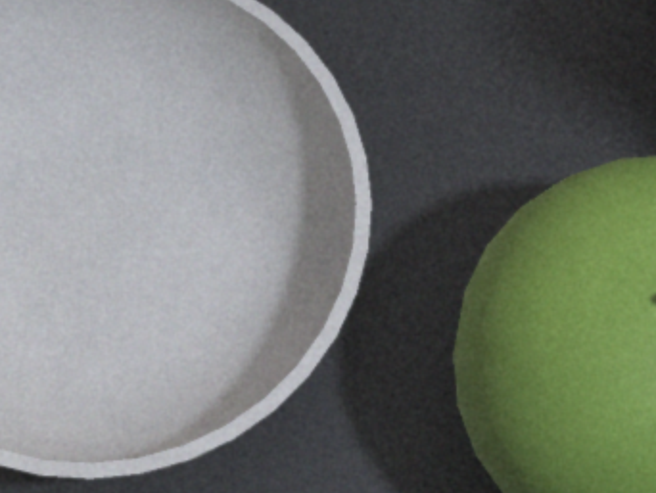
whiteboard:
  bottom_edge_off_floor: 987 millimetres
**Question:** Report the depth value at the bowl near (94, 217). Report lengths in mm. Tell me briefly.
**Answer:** Approximately 465 millimetres.

